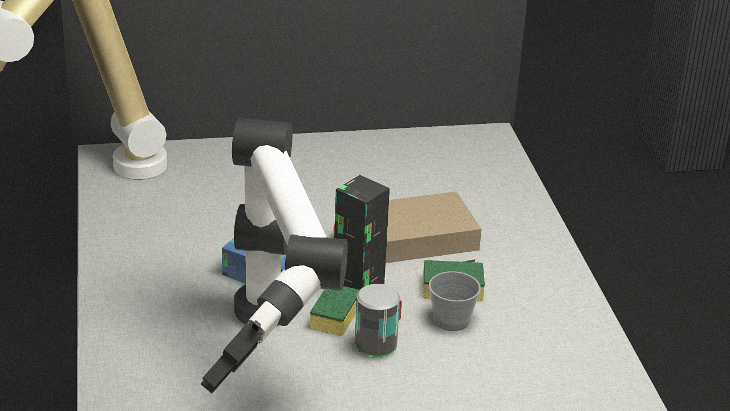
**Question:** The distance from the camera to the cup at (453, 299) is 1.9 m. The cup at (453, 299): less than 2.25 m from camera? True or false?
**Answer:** True.

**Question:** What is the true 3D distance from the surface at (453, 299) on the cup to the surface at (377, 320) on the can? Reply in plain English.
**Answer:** 0.17 m

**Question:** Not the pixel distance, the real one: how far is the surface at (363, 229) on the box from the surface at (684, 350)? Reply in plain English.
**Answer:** 1 m

